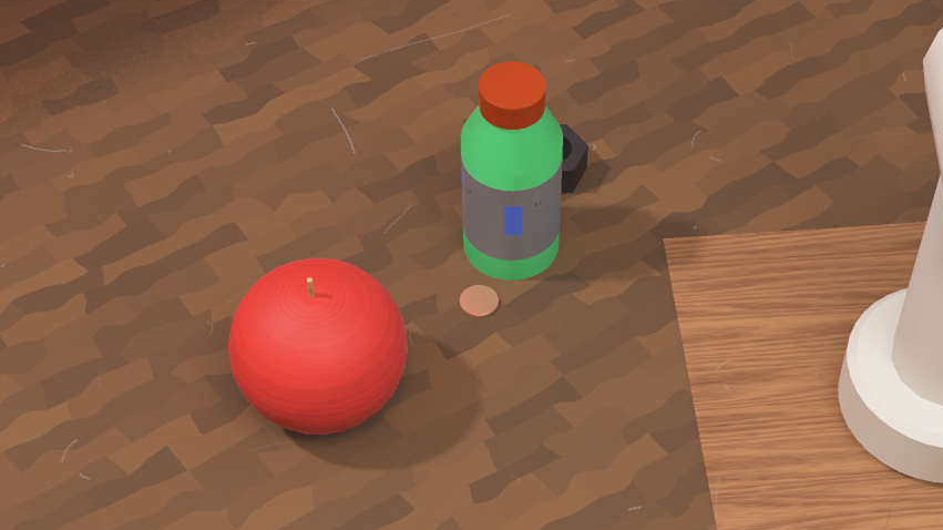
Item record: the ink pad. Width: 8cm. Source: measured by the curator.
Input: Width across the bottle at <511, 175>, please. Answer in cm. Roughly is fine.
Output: 5
